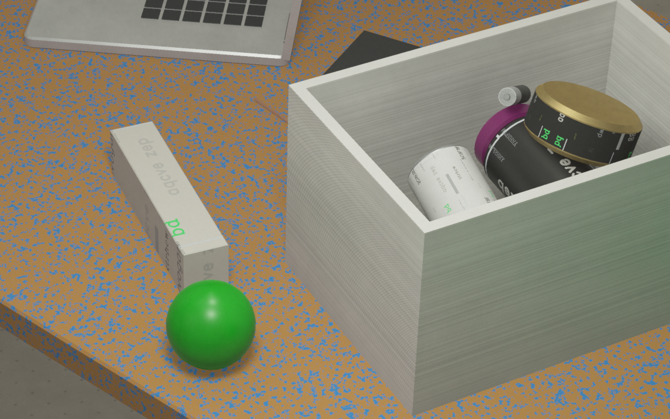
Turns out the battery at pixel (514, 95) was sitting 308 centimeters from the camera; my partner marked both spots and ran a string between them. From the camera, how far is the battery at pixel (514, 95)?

You said it's 308 centimeters.

